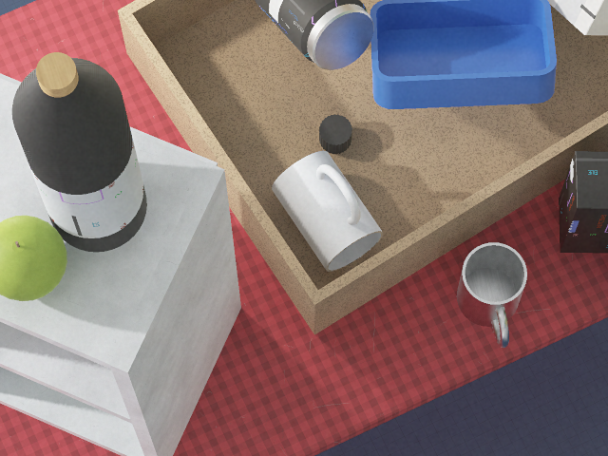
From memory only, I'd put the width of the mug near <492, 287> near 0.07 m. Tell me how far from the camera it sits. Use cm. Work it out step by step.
Actual size ≈ 6.7 cm
Edge pixels: (459, 283), (519, 300)
Size in pixels = √((519 − 459)² + (300 − 283)²) = 62 px
Focal length ≈ 2030 px
Distance = focal length × actual size ÷ size in pixels = 2030 × 6.7 ÷ 62 = 219.4 cm
